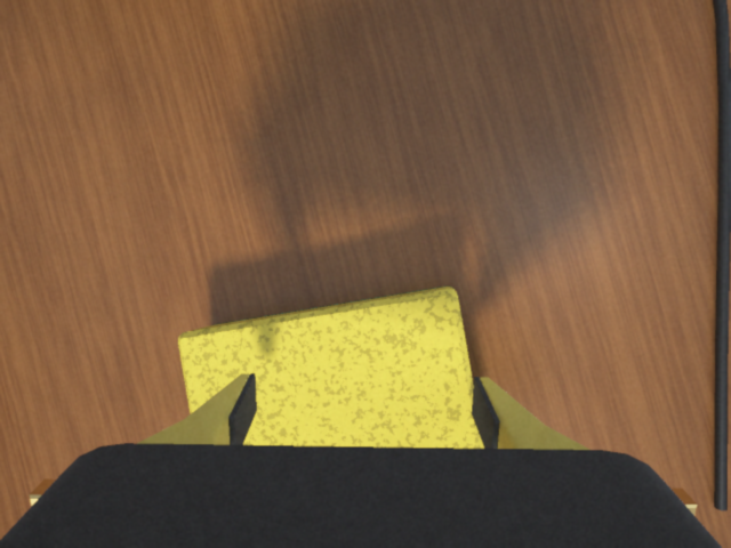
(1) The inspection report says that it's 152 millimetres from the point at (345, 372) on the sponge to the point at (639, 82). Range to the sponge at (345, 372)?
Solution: It's 180 millimetres away.
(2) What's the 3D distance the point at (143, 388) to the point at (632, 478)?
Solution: I get 197 millimetres.
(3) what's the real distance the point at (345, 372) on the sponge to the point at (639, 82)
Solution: 152 millimetres
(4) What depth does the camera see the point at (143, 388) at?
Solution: Depth: 223 millimetres.
